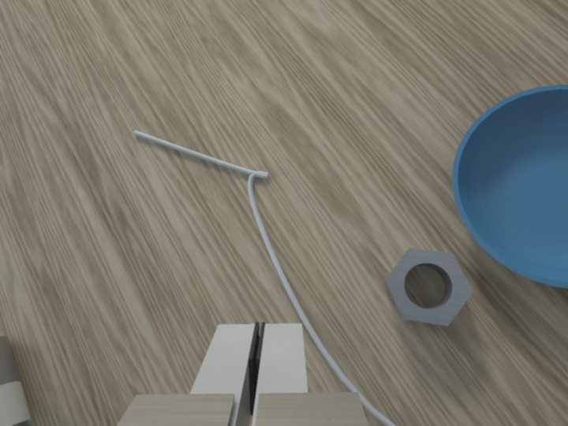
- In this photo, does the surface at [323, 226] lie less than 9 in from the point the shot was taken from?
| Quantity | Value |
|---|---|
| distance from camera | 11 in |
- no
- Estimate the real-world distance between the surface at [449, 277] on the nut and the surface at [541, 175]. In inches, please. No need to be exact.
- 4 in
